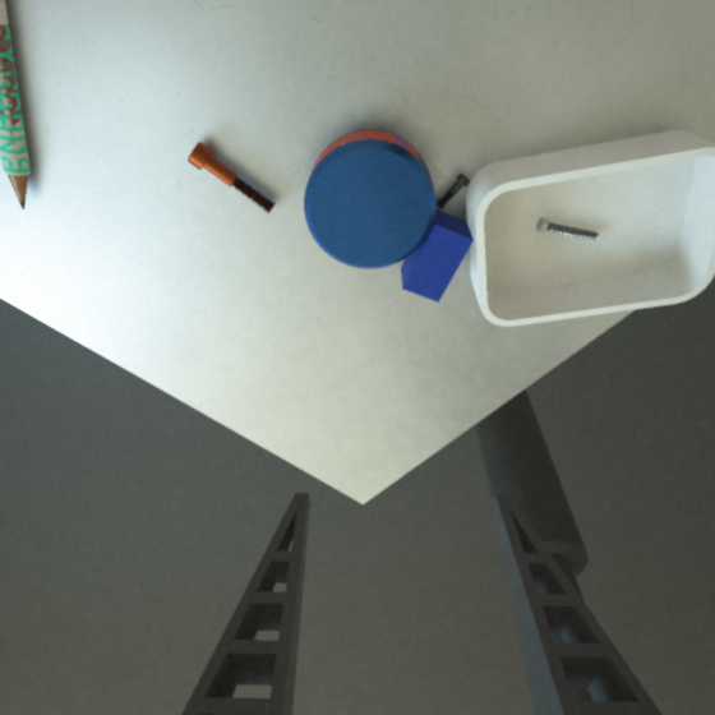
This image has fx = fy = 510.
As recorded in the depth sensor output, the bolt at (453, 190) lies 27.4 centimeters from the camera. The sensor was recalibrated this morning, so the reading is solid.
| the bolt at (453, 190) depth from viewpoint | 27.4 centimeters |
